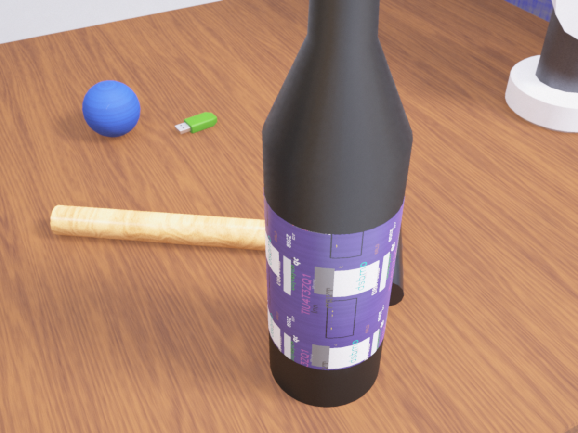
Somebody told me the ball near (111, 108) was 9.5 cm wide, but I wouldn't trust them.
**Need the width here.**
Just about 5.5 cm.

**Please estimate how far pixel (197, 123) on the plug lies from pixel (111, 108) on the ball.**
Somewhere around 8.8 cm.

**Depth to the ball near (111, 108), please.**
61.8 cm.

